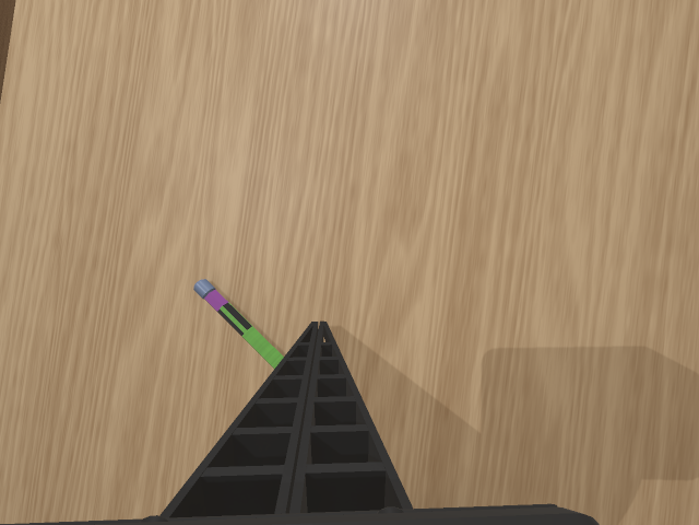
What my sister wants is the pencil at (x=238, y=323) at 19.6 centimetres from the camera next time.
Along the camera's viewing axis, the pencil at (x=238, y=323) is 14.1 centimetres out.
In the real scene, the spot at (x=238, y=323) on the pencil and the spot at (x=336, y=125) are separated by 11 centimetres, point to point.
